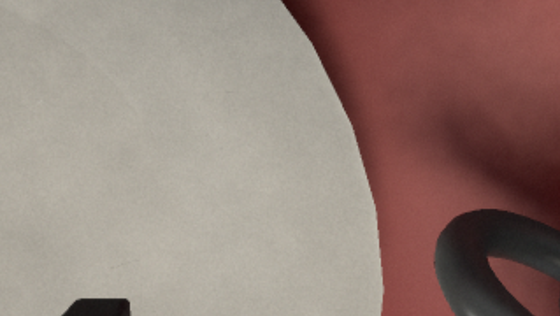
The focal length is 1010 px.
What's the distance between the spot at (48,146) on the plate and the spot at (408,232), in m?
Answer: 0.09 metres
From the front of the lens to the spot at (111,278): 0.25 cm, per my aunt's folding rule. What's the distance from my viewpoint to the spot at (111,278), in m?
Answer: 0.25 cm can't be right. It looks like about 0.25 metres.
